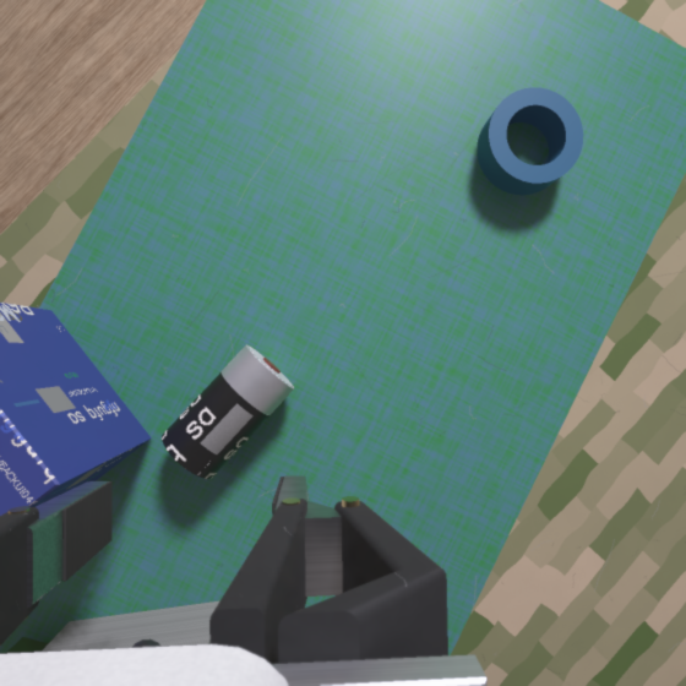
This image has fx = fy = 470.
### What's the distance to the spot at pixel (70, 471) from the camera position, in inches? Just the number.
6.9

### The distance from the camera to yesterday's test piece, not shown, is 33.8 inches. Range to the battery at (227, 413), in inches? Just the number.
8.8

